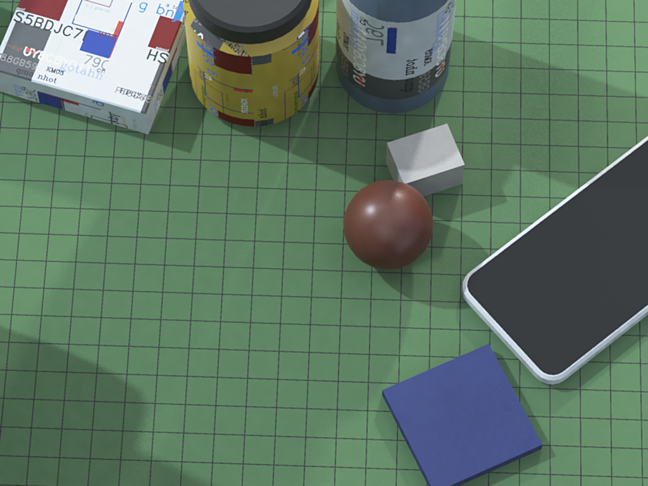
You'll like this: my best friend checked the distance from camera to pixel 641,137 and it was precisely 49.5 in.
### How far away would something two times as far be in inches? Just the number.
99

